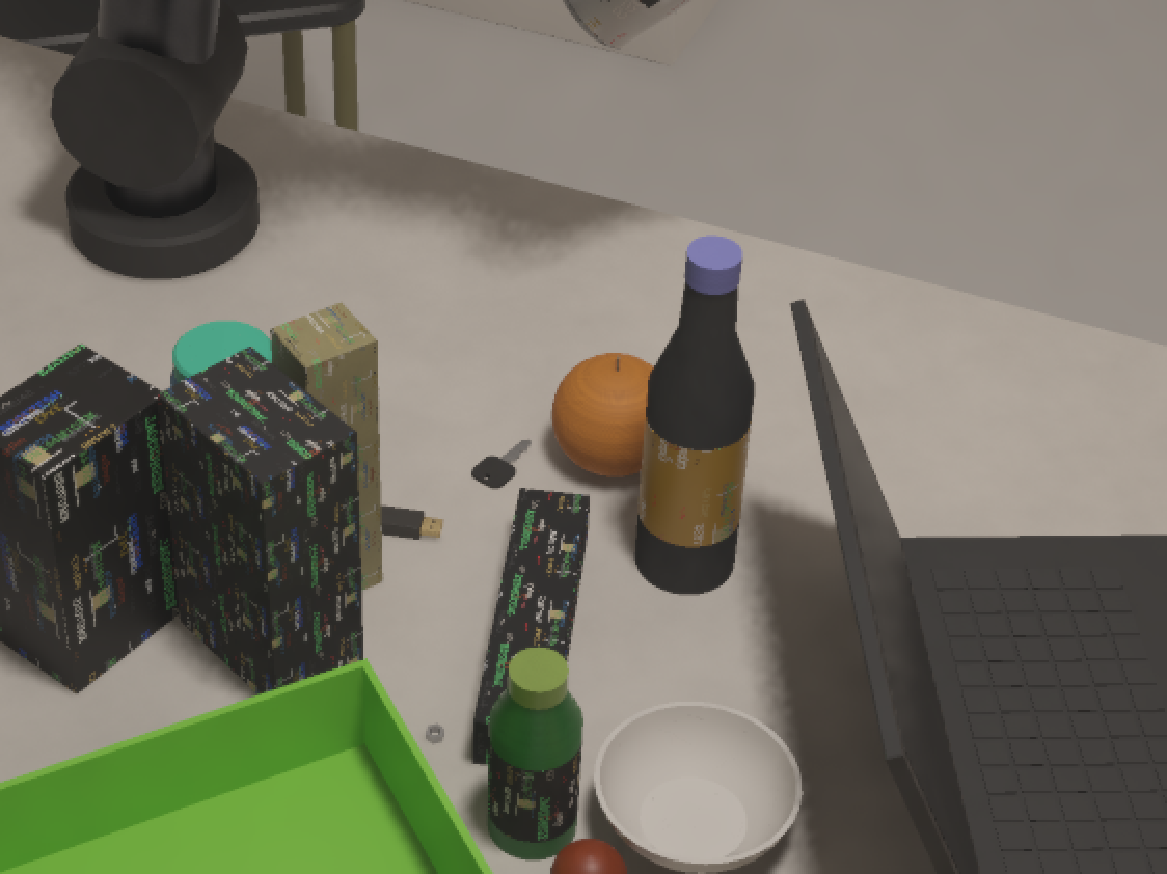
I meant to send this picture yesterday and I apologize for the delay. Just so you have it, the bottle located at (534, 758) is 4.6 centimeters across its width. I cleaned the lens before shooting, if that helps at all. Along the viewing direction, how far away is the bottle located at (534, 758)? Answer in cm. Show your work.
True size ≈ 4.6 cm (as stated)
Edges: (489, 754), (580, 754)
Size in the image = 580 − 489 = 91 px
Focal length ≈ 2270 px
Distance from the camera = focal length × true size / size in the image = 2270 × 4.6 / 91 = 114.7 cm
